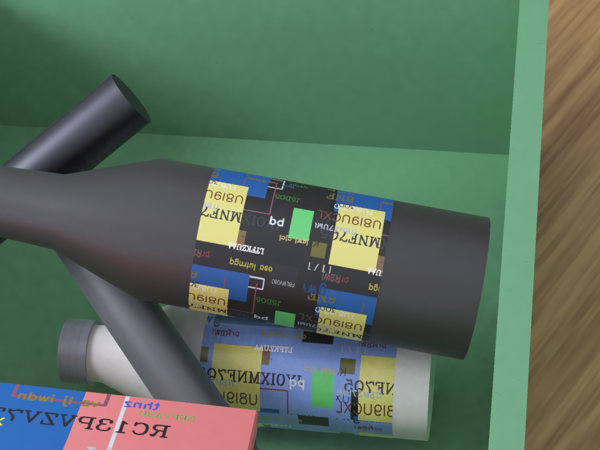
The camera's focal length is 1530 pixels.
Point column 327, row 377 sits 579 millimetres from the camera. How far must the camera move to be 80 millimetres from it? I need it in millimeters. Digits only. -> 499
